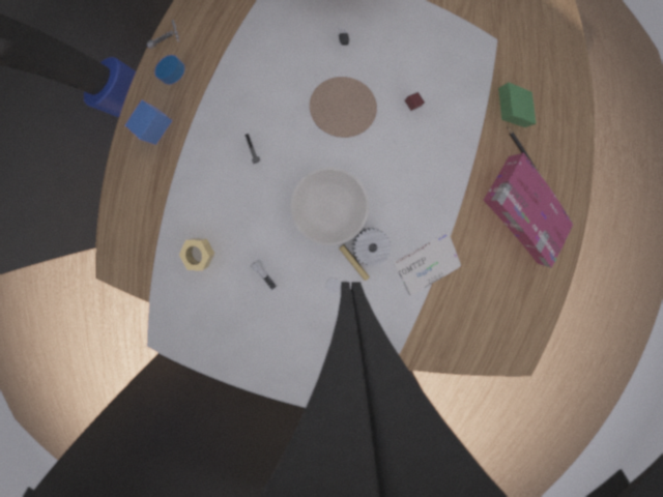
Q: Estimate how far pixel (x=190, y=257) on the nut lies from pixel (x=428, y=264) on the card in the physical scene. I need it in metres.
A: 0.315 meters
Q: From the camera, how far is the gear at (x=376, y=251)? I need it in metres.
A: 0.307 meters
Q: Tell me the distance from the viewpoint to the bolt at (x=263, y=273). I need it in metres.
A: 0.315 meters
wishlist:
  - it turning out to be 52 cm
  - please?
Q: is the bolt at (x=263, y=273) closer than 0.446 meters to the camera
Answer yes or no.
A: yes
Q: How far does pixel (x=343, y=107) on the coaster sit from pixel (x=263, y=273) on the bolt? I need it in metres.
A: 0.229 meters
